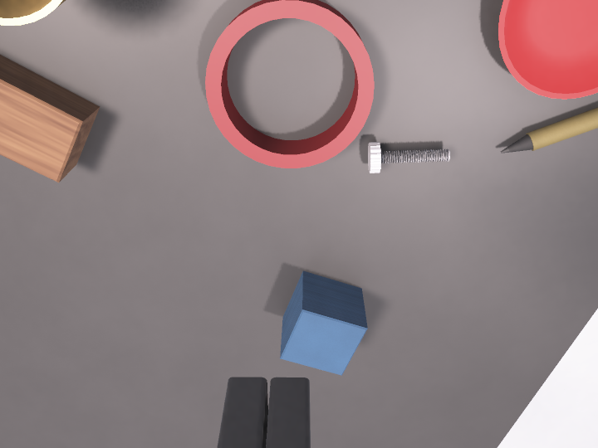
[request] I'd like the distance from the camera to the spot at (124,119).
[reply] 324 millimetres.
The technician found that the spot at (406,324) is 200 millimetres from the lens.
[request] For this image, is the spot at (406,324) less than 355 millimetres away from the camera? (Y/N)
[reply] Y.
